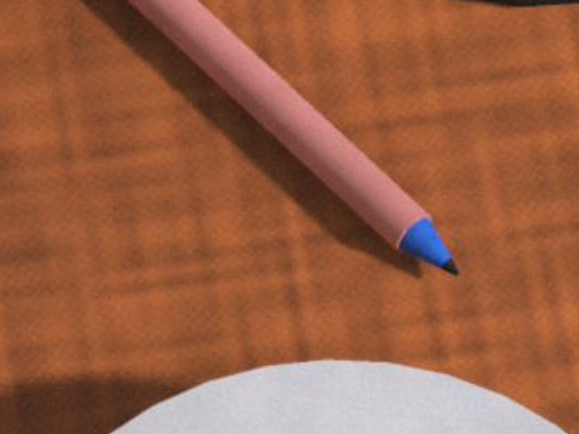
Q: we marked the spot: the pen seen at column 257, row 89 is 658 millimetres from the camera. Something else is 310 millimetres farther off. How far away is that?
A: 968 millimetres
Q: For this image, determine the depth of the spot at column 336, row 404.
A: 622 millimetres
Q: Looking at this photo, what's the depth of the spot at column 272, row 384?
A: 623 millimetres
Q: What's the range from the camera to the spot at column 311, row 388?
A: 623 millimetres
